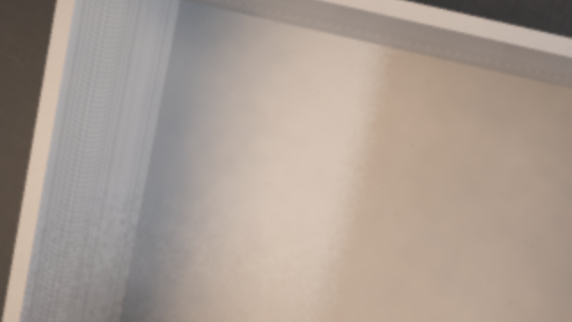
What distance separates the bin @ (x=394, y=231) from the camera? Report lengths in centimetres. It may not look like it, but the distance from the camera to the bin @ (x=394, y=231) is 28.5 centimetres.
28.5 centimetres.
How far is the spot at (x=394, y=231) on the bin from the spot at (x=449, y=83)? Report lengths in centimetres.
7.8 centimetres.
